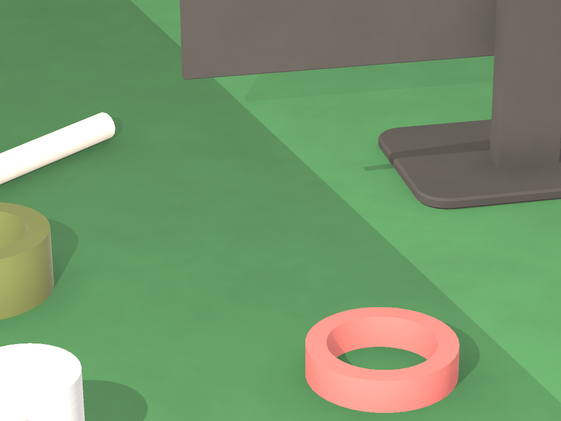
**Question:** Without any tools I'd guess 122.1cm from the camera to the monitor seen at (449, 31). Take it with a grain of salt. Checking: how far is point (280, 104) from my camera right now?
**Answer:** 164.3cm.

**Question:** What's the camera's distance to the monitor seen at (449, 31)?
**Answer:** 143.7cm.

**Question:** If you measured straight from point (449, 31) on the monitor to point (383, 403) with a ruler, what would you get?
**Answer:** 43.2cm.

